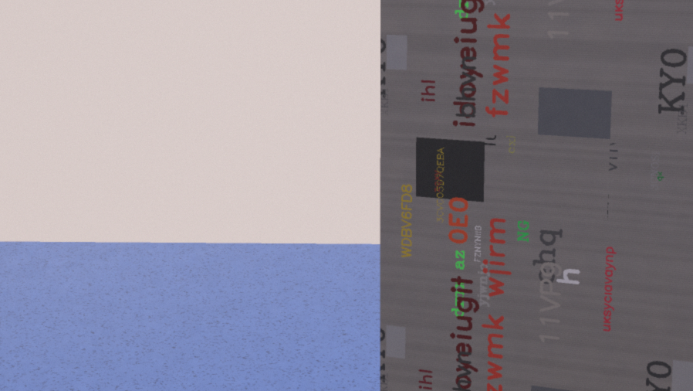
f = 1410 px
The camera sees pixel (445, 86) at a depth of 27cm.
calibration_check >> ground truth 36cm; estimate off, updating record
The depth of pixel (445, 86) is 36cm.
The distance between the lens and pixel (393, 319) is 38cm.
